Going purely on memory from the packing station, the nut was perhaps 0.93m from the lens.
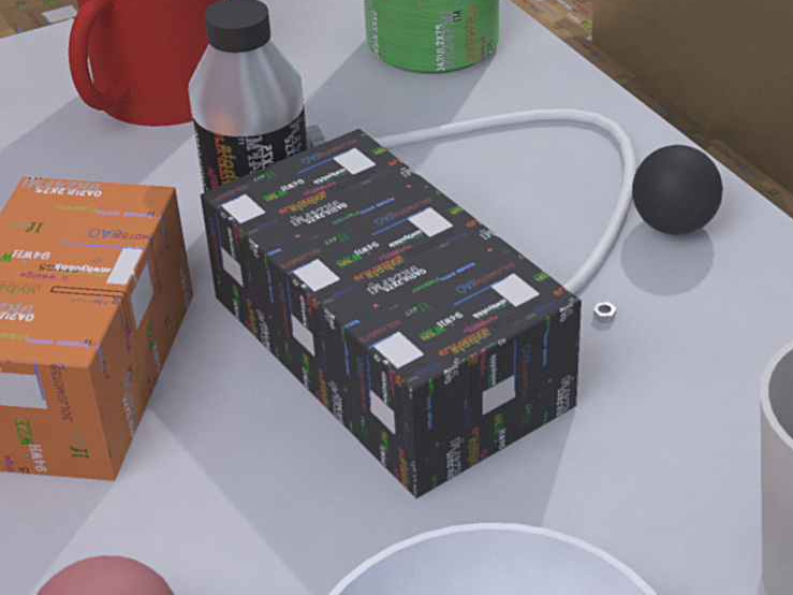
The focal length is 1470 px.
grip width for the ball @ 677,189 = 0.046m
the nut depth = 0.721m
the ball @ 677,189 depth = 0.739m
